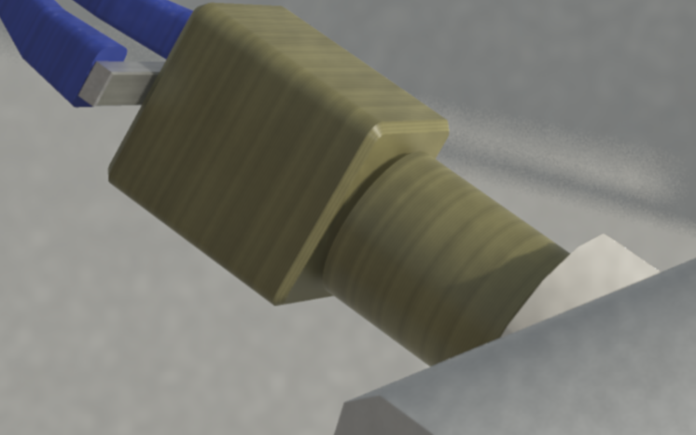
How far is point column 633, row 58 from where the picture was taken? 1166 mm
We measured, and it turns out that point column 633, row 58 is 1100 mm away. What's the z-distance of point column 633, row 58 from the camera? 1100 mm
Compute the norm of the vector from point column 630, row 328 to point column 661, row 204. 623 mm
